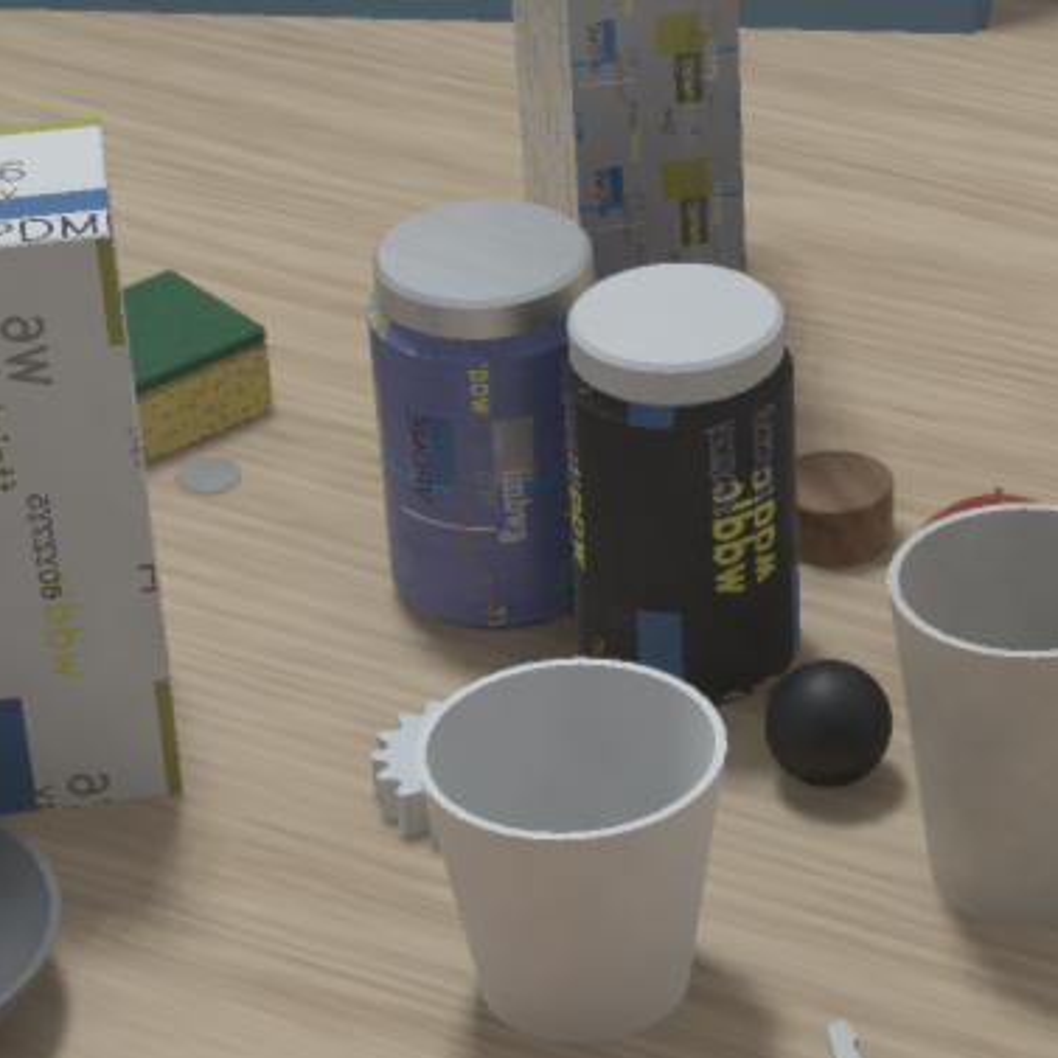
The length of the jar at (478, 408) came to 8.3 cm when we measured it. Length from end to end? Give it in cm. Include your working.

True size = 8.3 cm (your figure)
No estimate is needed, so the answer is 8.3 cm.
